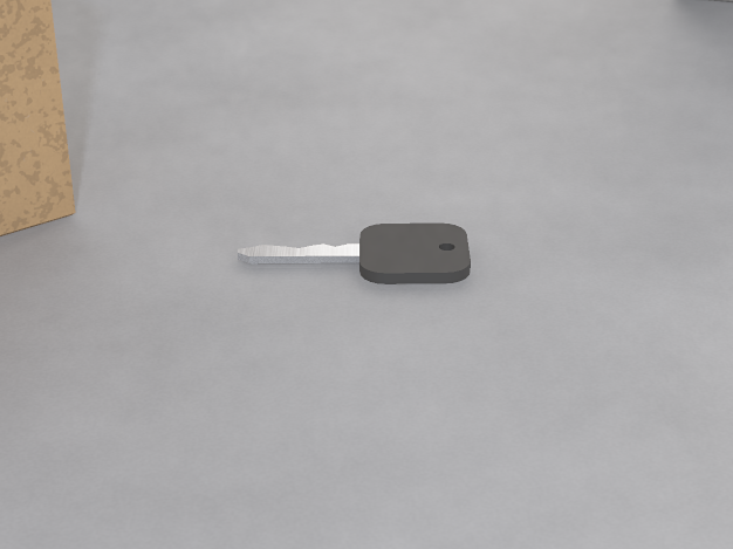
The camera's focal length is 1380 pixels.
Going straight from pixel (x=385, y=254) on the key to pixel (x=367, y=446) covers 0.075 m.
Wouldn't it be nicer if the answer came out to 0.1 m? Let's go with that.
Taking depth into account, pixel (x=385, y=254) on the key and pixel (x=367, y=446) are 0.075 m apart.
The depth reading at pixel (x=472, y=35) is 0.487 m.
